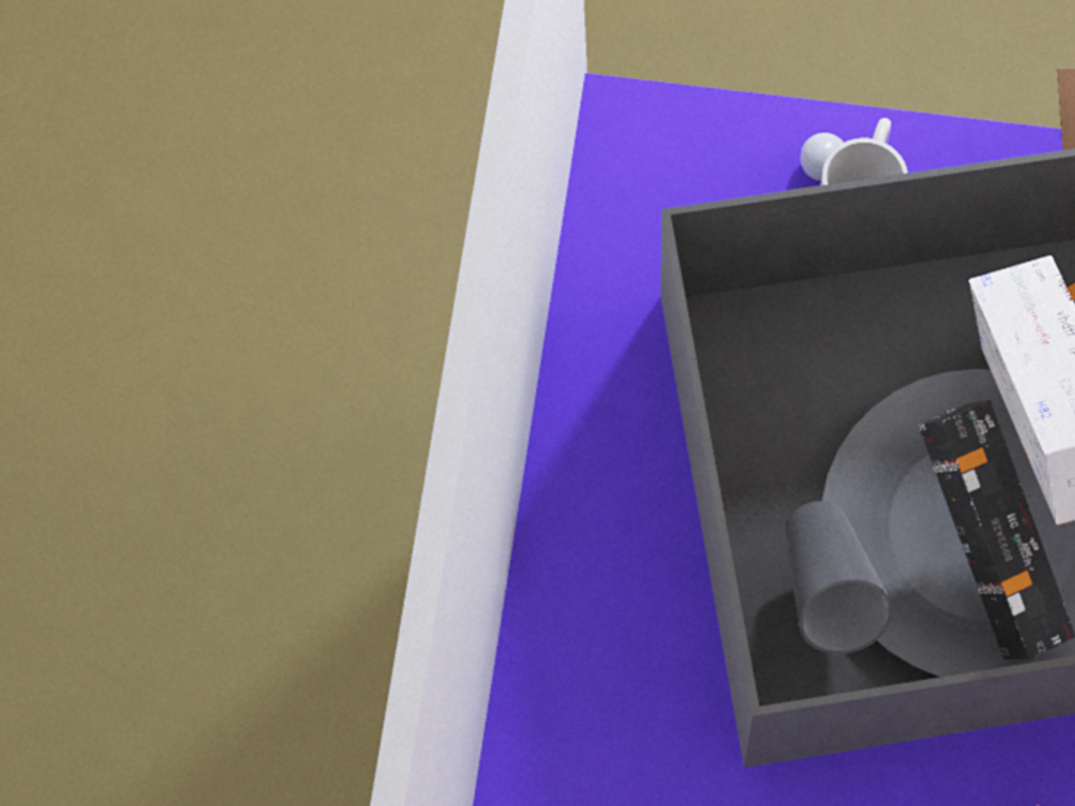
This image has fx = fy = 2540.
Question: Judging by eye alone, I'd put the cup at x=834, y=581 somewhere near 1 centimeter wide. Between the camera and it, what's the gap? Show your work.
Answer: Real span ≈ 6.3 cm
Edges: (792, 583), (874, 570)
Span in the image = √((874 - 792)² + (583 - 570)²) = 83 px
Depth = focal length · real span / span in the image = 2540 · 6.3 / 83 = 192.8 cm
